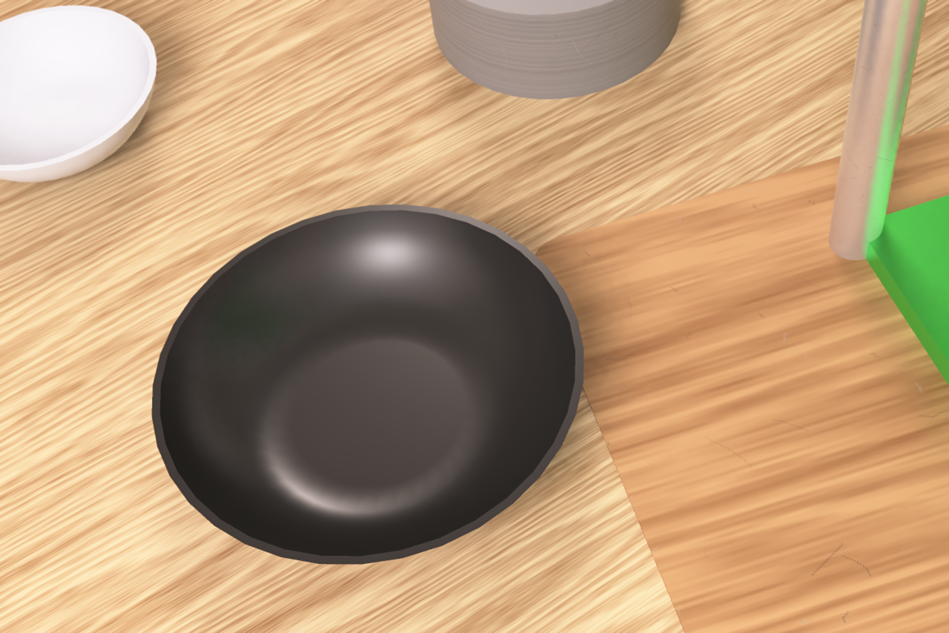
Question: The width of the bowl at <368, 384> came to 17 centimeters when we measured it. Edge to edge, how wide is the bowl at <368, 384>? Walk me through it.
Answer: True size = 17.0 cm (as stated)
There's nothing to calculate: the width is 17.0 cm.
